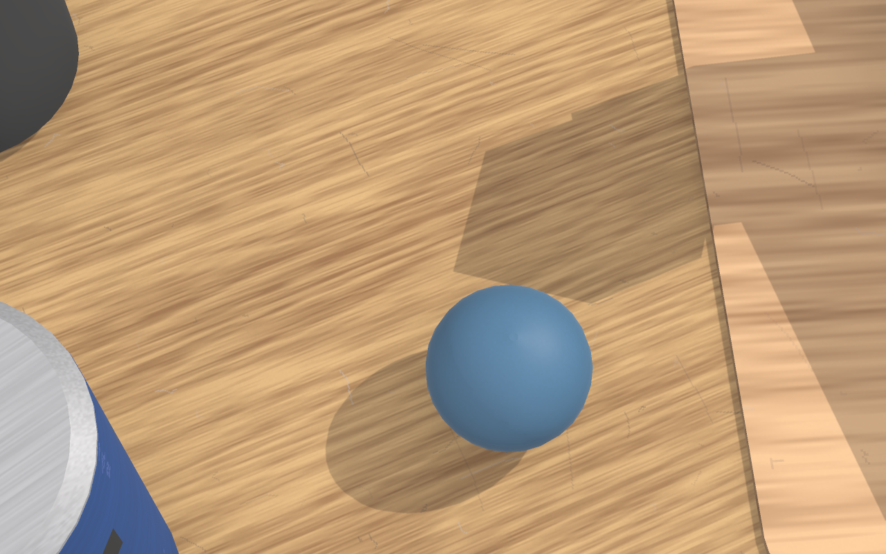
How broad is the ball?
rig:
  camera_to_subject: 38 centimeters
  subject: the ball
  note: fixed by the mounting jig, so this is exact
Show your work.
Distance = 38.0 cm (as stated)
Edges: (450, 309), (568, 427)
Span in the image = sqrt((568 - 450)^2 + (427 - 309)^2) = 167 px
Focal length: about 1530 px
Actual span = distance * span in the image / focal length = 38.0 * 167 / 1530 = 4.1 cm
